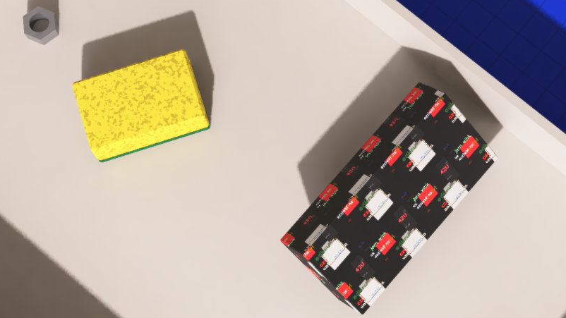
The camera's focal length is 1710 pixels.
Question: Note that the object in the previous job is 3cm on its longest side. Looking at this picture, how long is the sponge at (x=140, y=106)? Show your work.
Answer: Distance from the camera: about 136.4 cm
Edges: (83, 123), (198, 88)
Span in the image = sqrt((198 - 83)^2 + (123 - 88)^2) = 120 px
Real span = distance from the camera * span in the image / focal length = 136.4 * 120 / 1710 = 9.6 cm
